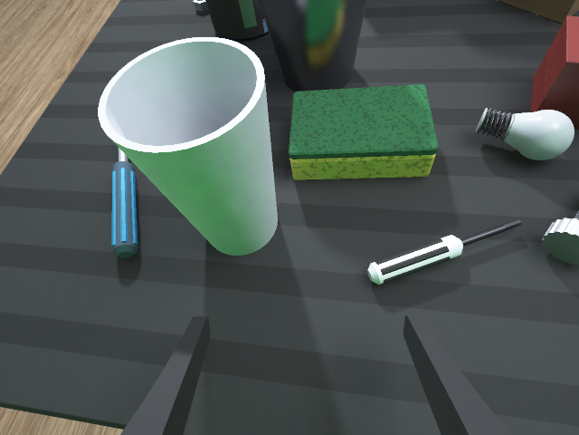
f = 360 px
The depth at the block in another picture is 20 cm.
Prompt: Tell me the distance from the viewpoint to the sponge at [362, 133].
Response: Approx. 21.7 cm.

